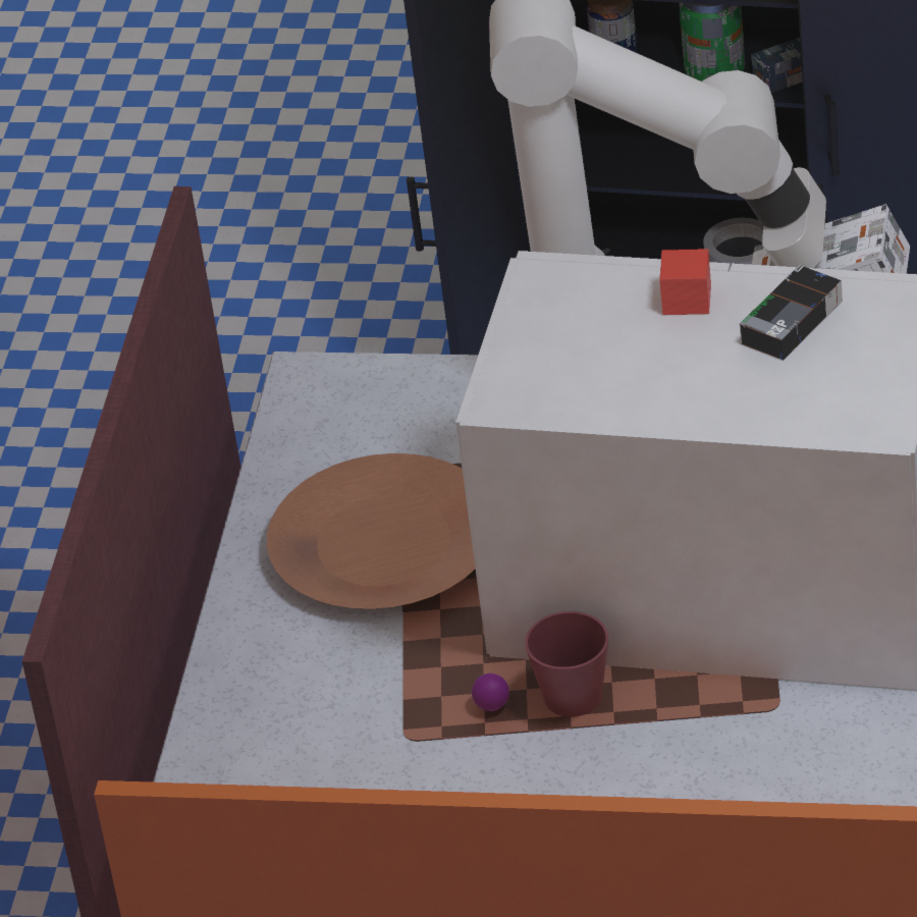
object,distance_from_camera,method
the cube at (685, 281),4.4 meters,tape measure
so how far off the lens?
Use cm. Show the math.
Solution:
Distance = 440.0 cm, as given
No estimate is needed, so the answer is 440.0 cm.
